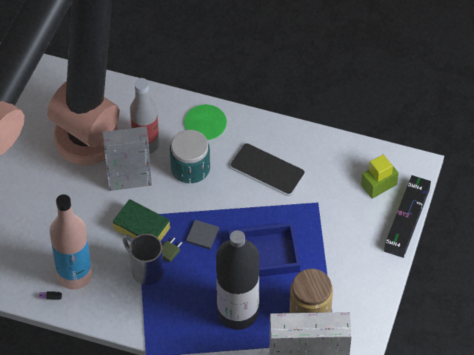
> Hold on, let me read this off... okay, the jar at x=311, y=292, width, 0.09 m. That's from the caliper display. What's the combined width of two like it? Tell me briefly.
That comes to 0.18 m.
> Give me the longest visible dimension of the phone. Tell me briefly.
It's 0.16 m long.
